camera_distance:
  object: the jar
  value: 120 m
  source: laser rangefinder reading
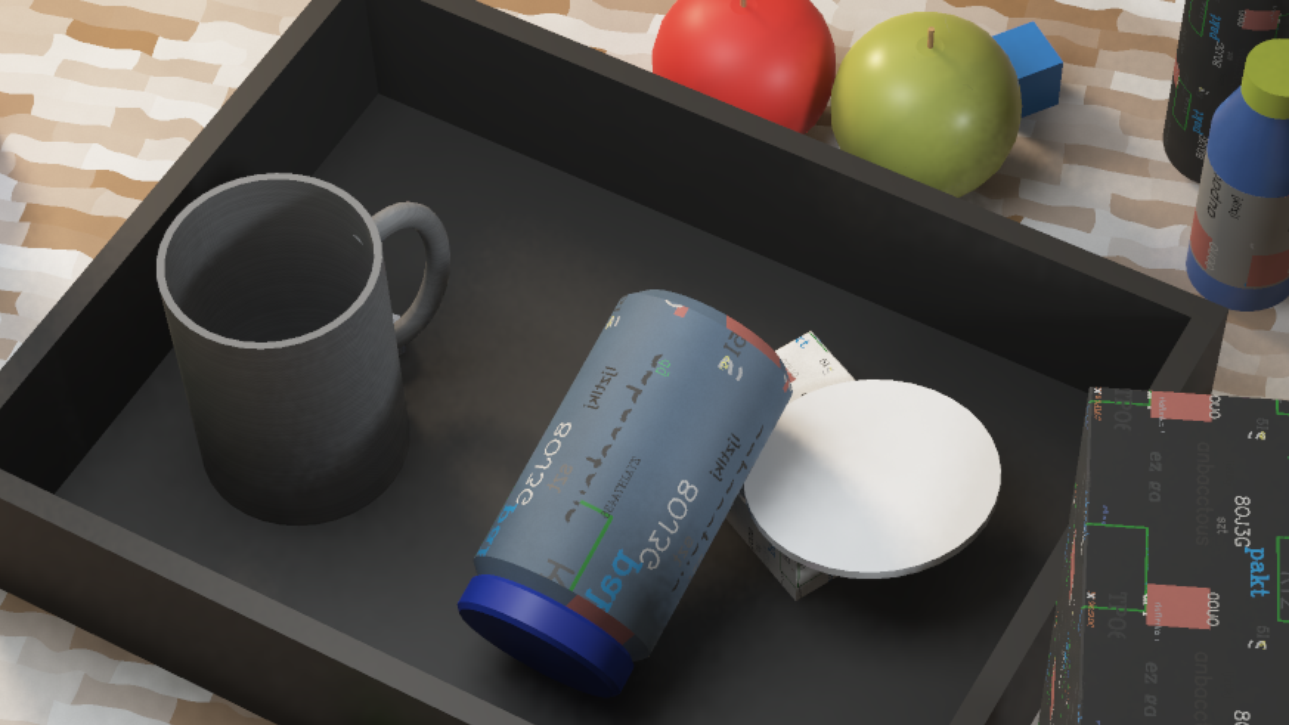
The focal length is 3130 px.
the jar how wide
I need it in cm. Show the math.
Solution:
120 m can't be right, so I'll go by the picture.
Depth: about 116.8 cm
Edges: (541, 442), (712, 538)
Size in the image = sqrt((712 - 541)^2 + (538 - 442)^2) = 196 px
True size = depth * size in the image / focal length = 116.8 * 196 / 3130 = 7.3 cm
